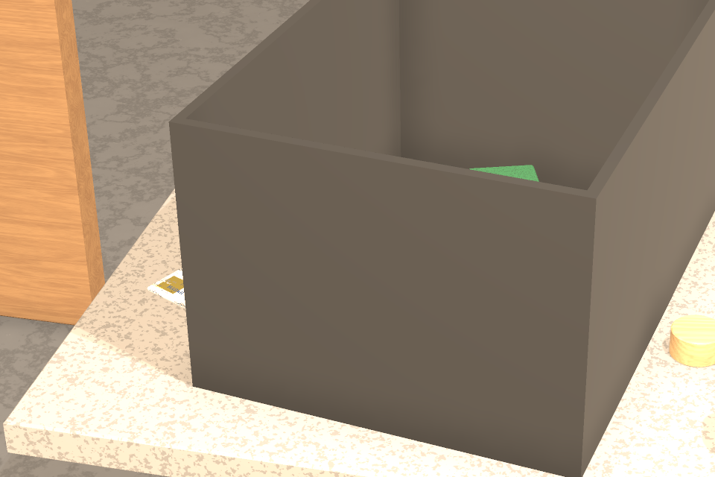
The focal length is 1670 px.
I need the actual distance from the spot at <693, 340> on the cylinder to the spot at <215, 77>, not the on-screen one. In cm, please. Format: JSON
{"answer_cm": 216.1}
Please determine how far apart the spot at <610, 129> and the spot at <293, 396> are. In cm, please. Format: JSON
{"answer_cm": 41.4}
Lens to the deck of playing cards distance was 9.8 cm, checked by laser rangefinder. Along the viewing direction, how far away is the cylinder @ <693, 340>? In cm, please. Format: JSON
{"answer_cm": 124.2}
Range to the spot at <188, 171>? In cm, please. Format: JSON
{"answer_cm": 114.7}
